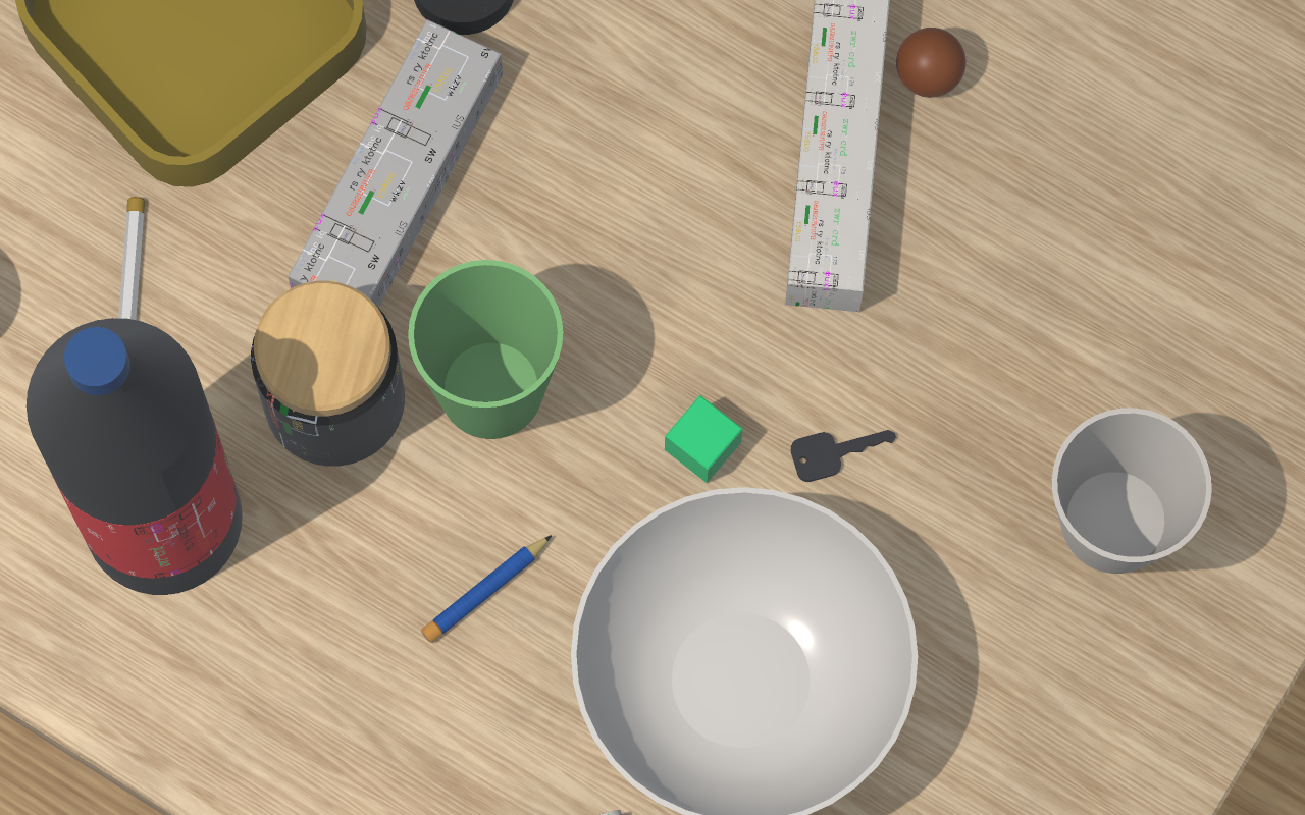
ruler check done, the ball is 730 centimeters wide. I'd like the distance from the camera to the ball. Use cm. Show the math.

730 centimeters can't be right, so I'll go by the picture.
True size: about 3.9 cm
Edges: (906, 38), (955, 86)
Size in pixels = sqrt((955 - 906)^2 + (86 - 38)^2) = 69 px
Focal length: about 4130 px
Depth = focal length * true size / size in pixels = 4130 * 3.9 / 69 = 233.4 cm
